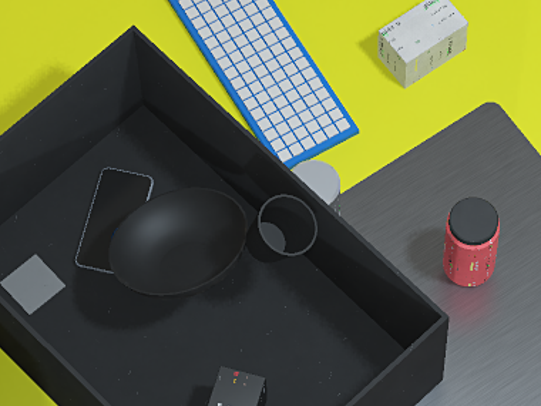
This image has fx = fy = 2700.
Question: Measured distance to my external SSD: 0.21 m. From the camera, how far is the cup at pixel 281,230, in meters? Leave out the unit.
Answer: 3.62

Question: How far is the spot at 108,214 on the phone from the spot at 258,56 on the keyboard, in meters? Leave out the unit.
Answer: 0.32

